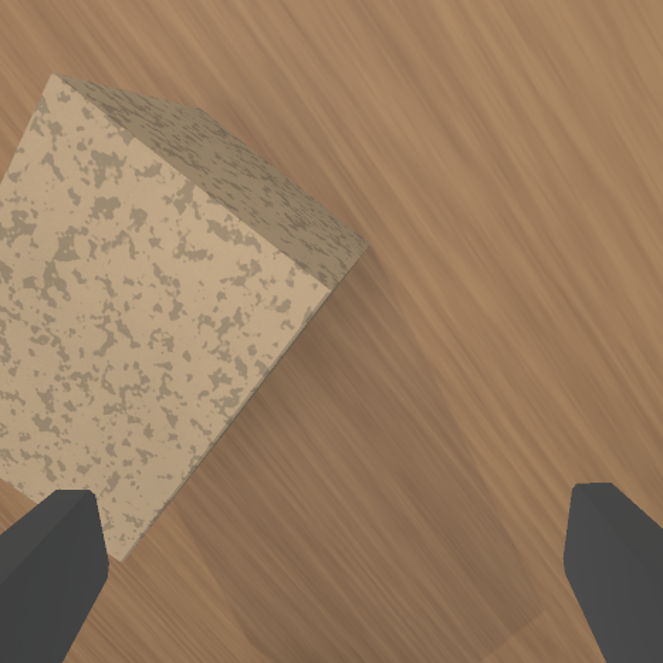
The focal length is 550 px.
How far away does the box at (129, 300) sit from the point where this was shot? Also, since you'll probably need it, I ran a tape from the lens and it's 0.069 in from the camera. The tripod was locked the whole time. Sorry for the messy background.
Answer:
That 0.069 in doesn't fit this picture. I'd estimate 5.9 in.
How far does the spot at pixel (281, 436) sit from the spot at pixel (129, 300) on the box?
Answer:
5.1 in
